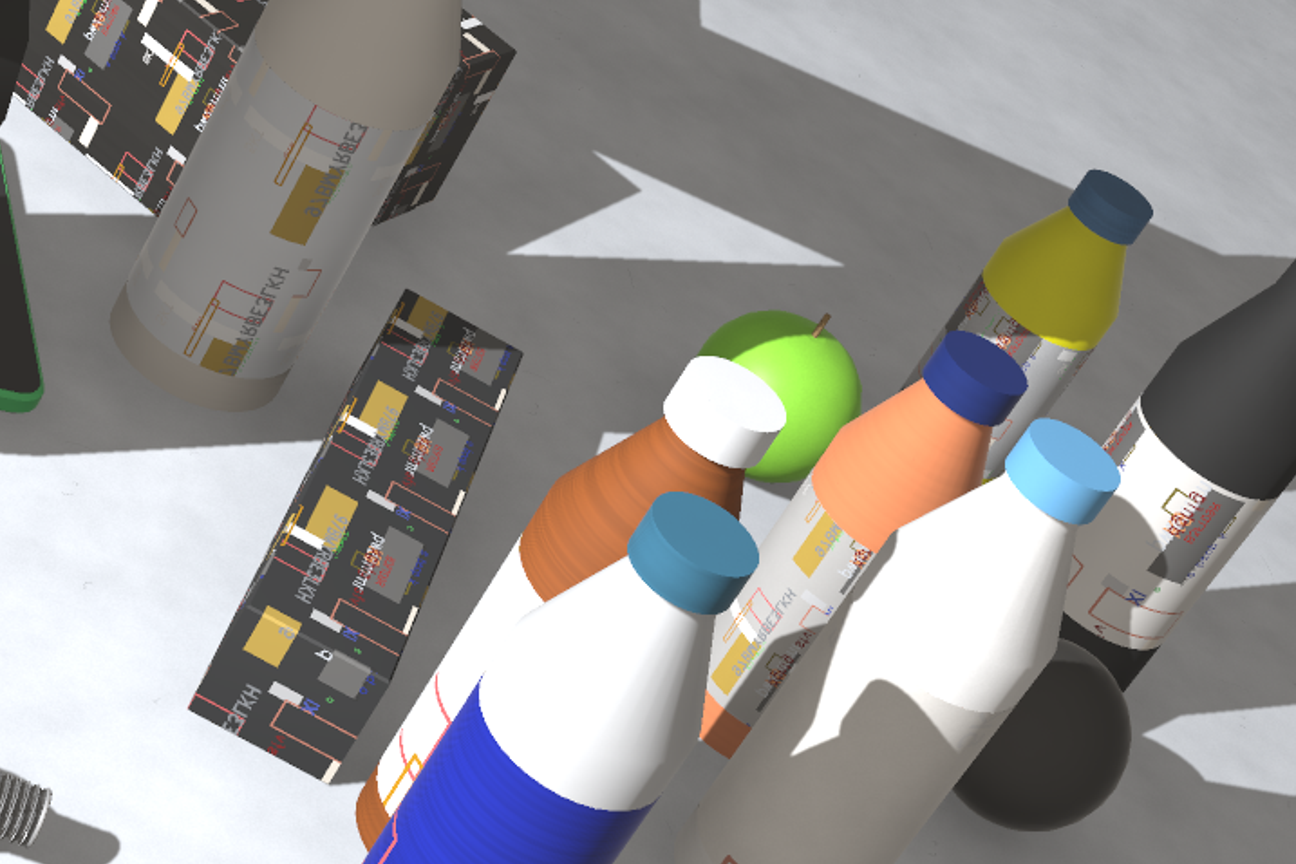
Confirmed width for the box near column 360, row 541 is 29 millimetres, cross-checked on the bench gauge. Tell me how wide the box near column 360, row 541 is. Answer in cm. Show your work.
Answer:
Actual span = 2.9 cm (your figure)
There's nothing to calculate: the width is 2.9 cm.
